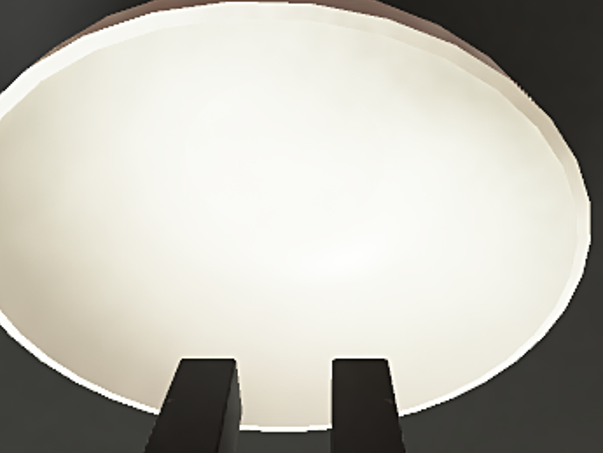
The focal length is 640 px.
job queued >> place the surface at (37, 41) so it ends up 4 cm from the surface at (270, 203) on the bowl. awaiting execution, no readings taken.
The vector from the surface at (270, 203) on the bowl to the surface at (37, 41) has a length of 8 cm.
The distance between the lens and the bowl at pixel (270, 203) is 21 cm.
